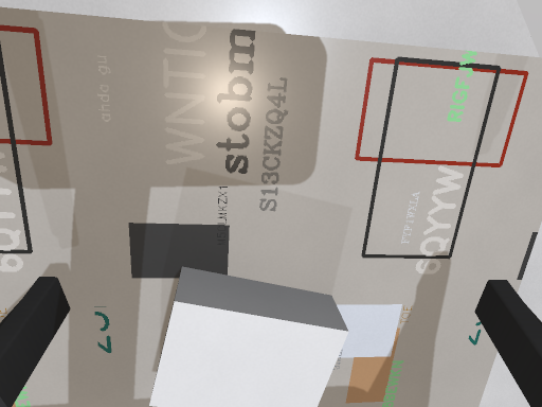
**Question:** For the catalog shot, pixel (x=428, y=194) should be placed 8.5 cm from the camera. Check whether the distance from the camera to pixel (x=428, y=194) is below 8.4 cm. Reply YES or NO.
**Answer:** NO

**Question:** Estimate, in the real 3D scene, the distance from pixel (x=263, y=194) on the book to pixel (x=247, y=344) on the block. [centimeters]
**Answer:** 4.1

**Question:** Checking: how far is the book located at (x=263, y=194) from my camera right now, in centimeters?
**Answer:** 10.4

